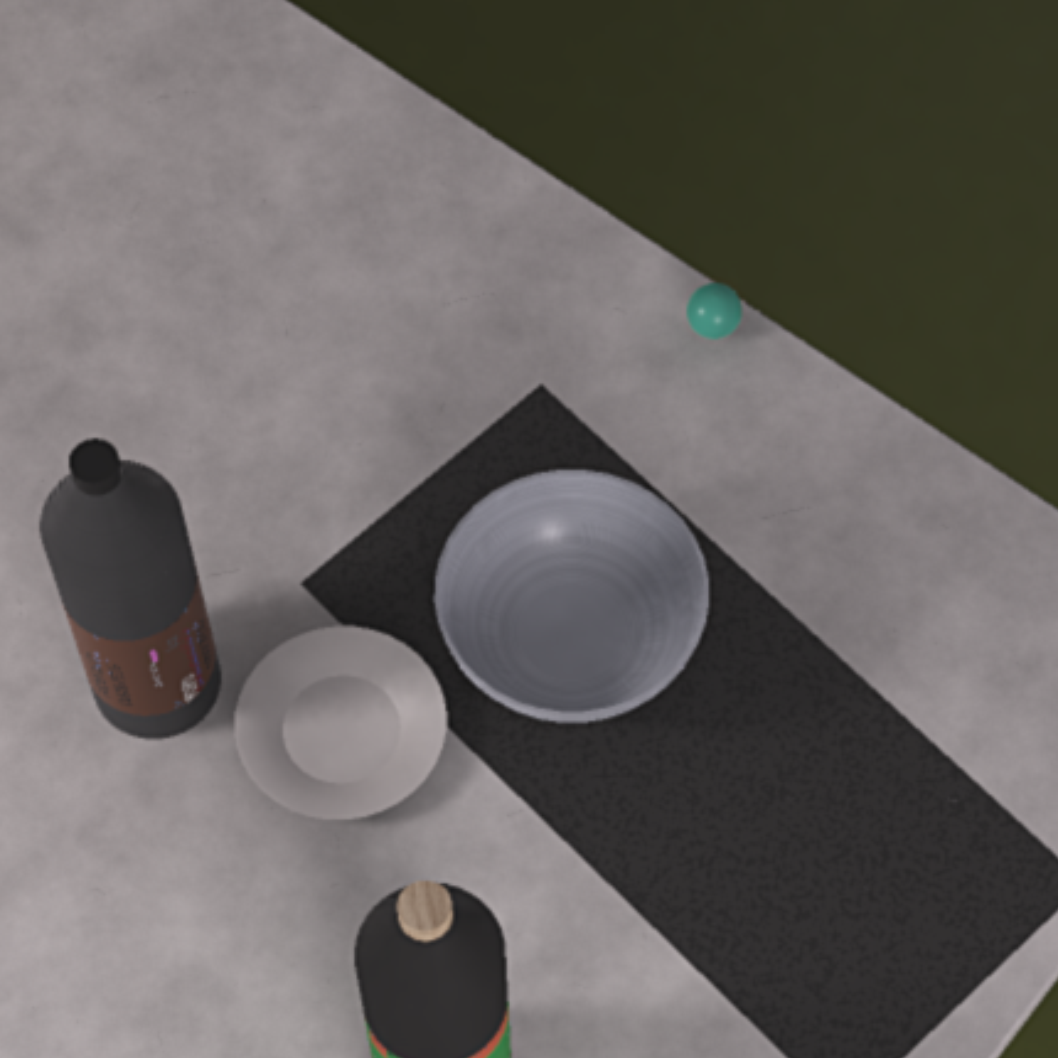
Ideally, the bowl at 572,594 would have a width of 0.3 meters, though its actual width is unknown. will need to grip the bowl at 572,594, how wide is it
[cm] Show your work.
Depth ≈ 210.8 cm
Edge pixels: (436, 596), (707, 596)
Span in pixels = 707 - 436 = 271 px
Focal length ≈ 3120 px
Real span = depth * span in pixels / focal length = 210.8 * 271 / 3120 = 18.3 cm
